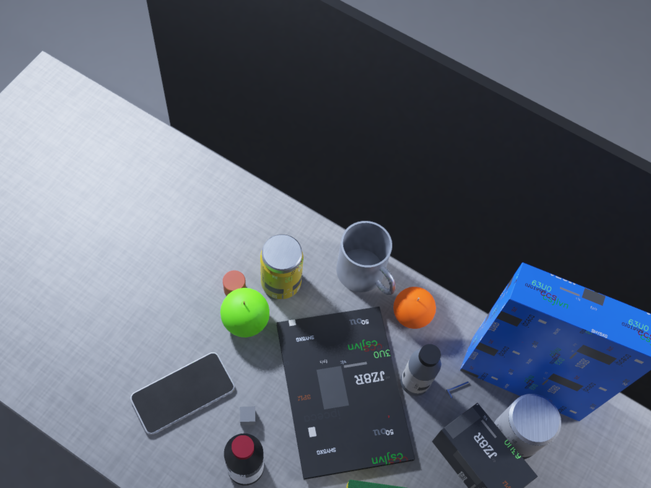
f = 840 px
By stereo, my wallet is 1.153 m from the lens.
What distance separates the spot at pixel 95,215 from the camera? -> 1.413 m.
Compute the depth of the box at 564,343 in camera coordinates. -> 1.102 m.
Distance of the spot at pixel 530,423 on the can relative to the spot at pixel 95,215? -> 0.777 m.
